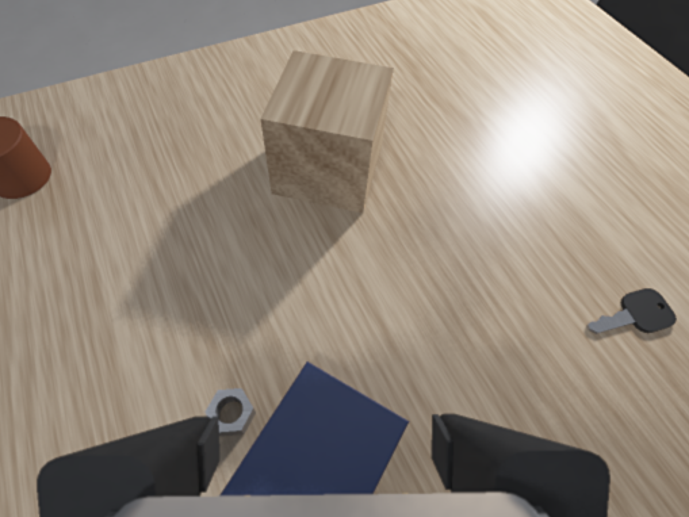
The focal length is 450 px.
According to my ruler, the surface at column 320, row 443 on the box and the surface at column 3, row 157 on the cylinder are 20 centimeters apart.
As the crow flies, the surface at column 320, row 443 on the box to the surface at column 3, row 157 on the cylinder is 20 centimeters.
